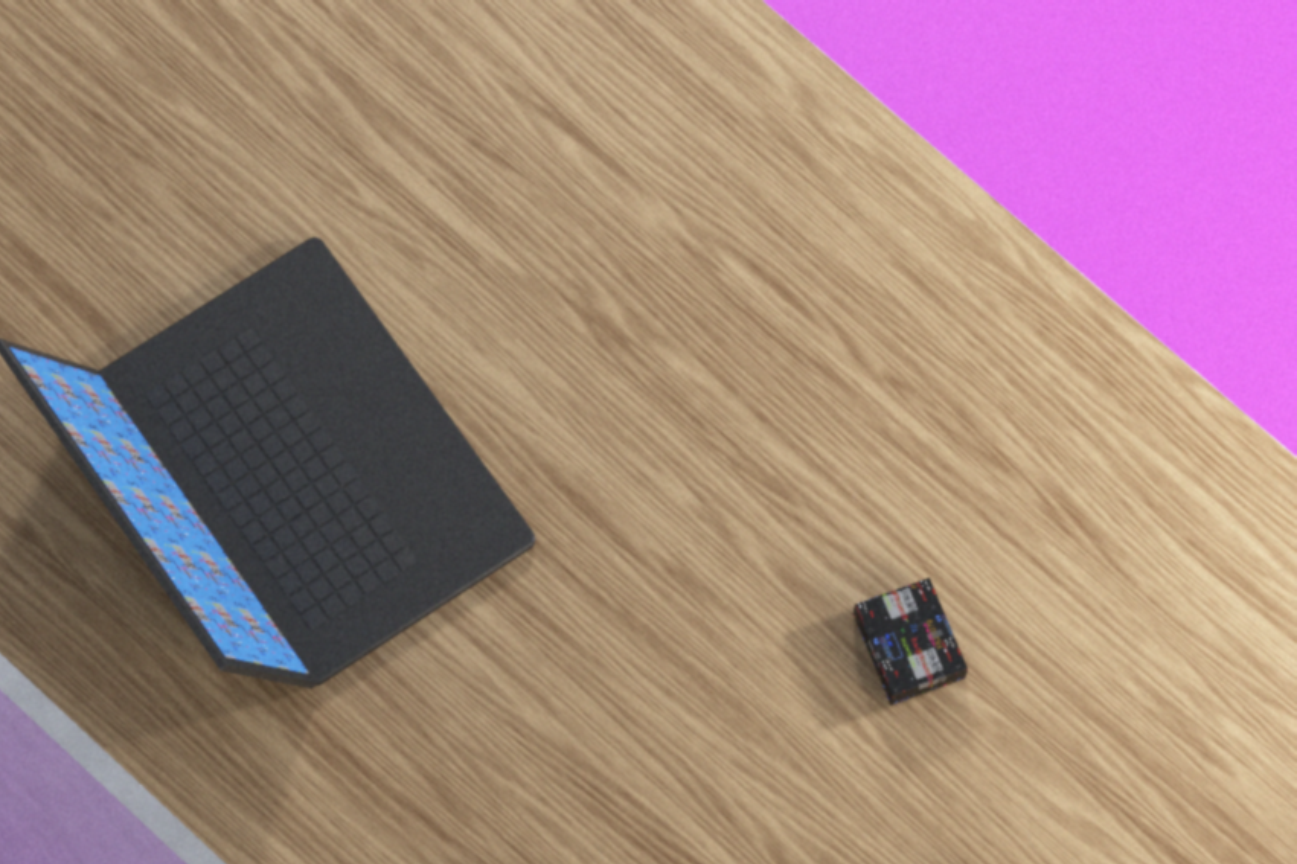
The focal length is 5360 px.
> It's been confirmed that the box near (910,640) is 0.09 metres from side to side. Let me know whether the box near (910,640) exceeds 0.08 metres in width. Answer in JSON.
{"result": true}
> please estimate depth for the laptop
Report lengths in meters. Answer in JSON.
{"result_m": 5.77}
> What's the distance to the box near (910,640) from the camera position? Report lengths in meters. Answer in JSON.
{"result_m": 5.69}
